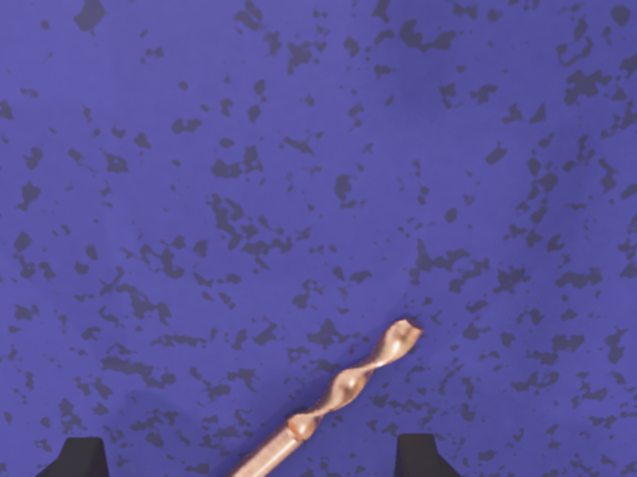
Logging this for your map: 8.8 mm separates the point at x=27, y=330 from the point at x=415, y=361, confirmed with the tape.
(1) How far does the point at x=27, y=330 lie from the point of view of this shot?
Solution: The depth is 14.6 cm.
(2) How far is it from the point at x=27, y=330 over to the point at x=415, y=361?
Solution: 8.8 mm can't be right. It looks like about 8.8 cm.
